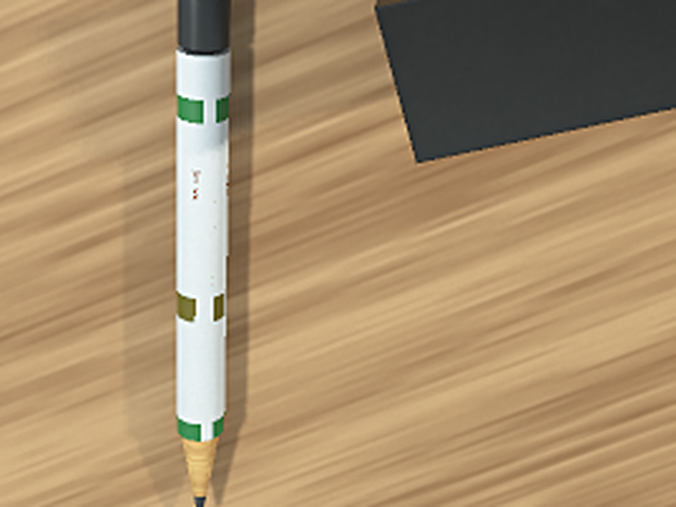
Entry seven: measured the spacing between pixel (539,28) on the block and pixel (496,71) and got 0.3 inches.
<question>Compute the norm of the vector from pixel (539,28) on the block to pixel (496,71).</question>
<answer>0.3 inches.</answer>
